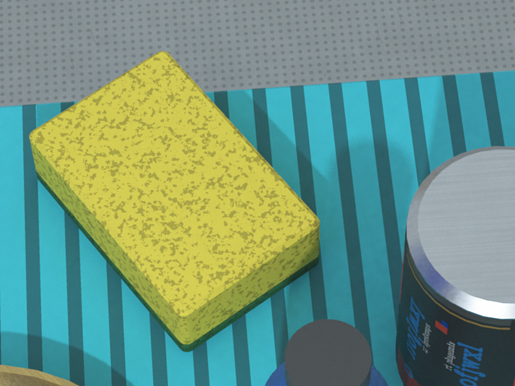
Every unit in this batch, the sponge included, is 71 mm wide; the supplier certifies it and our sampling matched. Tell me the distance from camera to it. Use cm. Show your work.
True span = 7.1 cm (your figure)
Endpoints: (103, 257), (245, 138)
Span in pixels = √((245 − 103)² + (257 − 138)²) = 185 px
Focal length ≈ 2140 px
Distance = focal length × true span ÷ span in pixels = 2140 × 7.1 ÷ 185 = 82.1 cm
